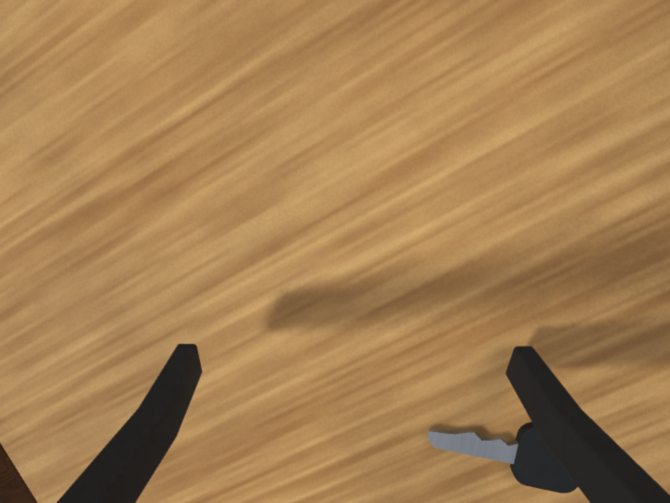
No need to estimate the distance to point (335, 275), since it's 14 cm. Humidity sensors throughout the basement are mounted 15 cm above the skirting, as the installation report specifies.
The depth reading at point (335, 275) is 14 cm.
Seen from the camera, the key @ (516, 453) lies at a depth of 13.7 cm.
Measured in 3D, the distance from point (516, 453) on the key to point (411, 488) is 4.3 cm.
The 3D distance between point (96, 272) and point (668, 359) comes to 21.7 cm.
